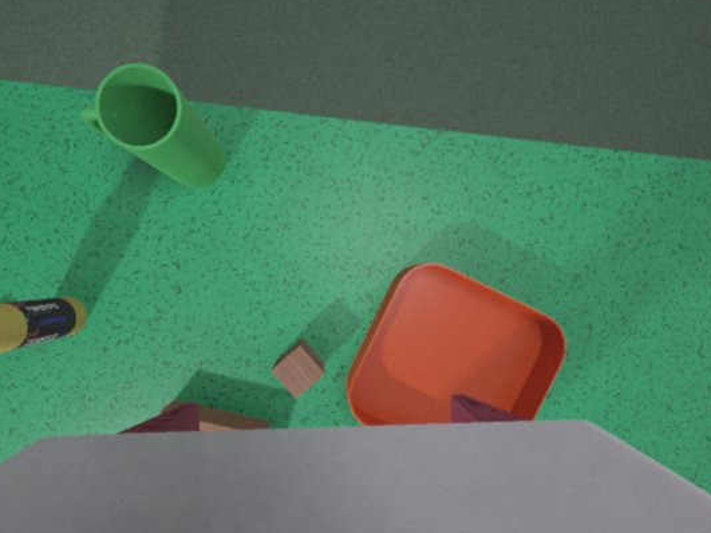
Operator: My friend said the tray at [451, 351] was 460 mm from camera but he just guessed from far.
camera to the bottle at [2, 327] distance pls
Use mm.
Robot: 238mm.
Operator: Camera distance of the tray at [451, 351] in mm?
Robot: 373mm.
